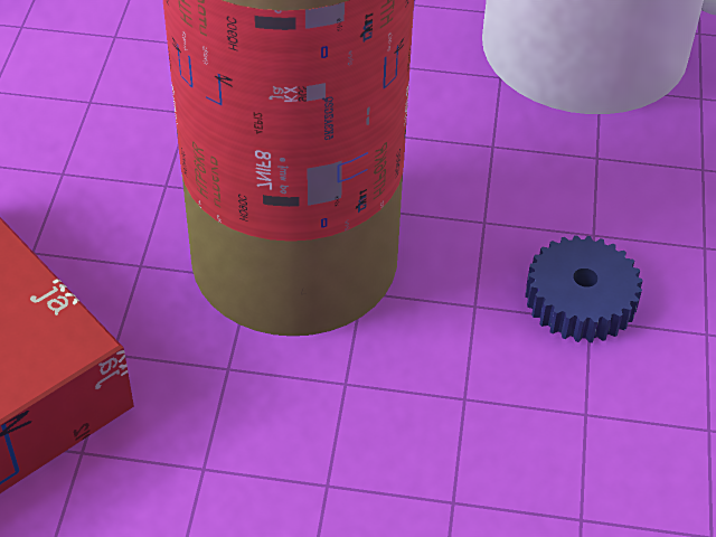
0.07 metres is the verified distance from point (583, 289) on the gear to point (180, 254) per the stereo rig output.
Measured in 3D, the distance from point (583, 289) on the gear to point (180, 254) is 0.07 metres.
